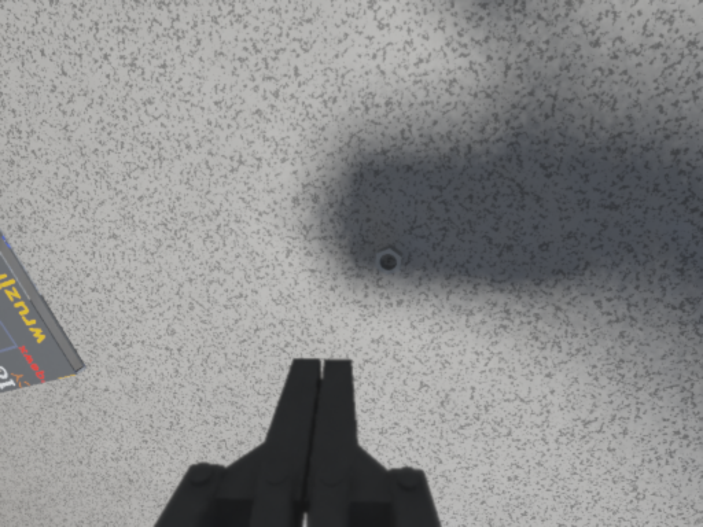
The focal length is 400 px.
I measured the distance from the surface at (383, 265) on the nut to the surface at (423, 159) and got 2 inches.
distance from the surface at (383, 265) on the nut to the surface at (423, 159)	2 inches
